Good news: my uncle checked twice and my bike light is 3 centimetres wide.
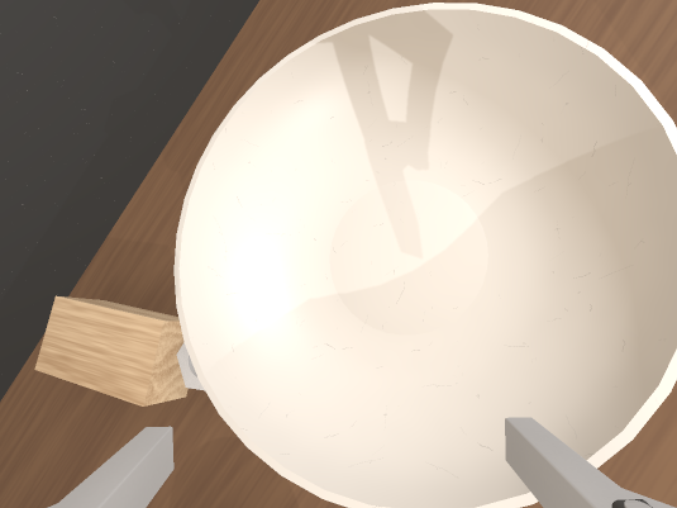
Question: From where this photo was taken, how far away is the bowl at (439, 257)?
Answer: 18.1 centimetres

